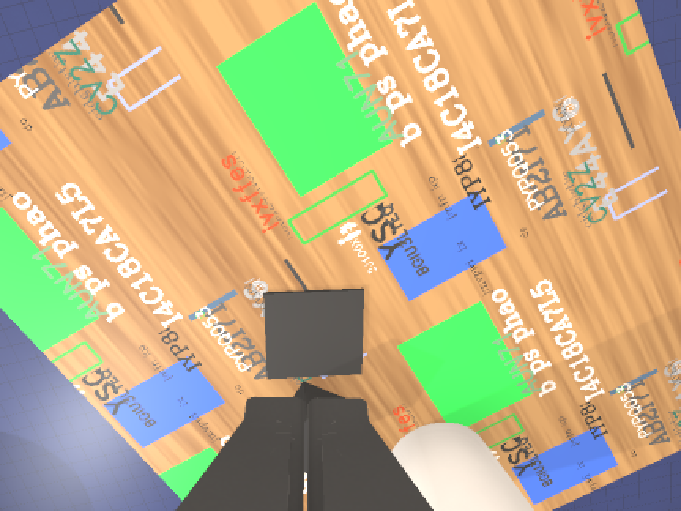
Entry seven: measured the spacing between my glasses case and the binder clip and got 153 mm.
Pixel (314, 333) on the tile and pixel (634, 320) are 181 mm apart.
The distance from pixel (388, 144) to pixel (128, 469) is 243 mm.
